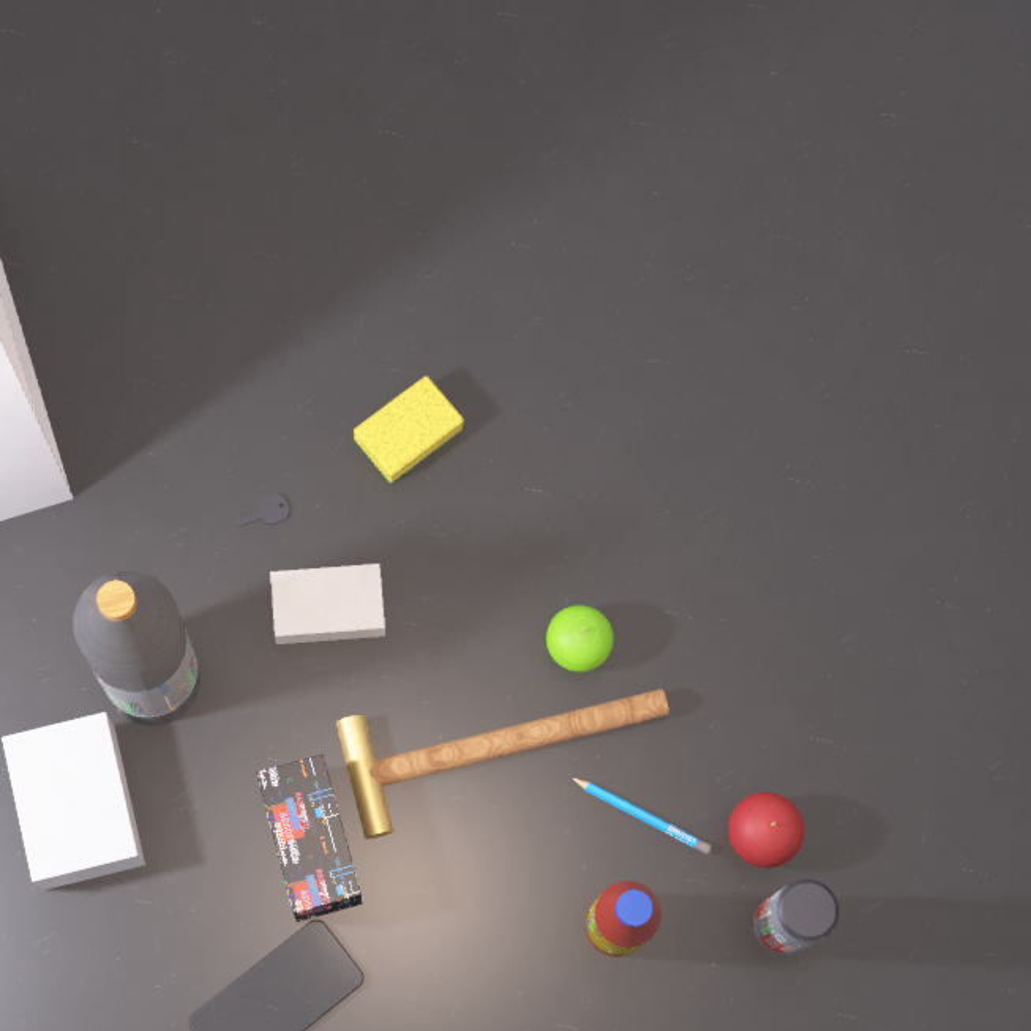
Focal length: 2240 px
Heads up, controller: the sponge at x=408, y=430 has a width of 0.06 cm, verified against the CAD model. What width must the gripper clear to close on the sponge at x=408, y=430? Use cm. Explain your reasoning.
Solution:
0.06 cm can't be right, so I'll go by the picture.
Depth ≈ 210.6 cm
Opposite edges: (388, 403), (427, 455)
Size in the image = √((427 − 388)² + (455 − 403)²) = 65 px
Actual size = depth × size in the image / focal length = 210.6 × 65 / 2240 = 6.1 cm
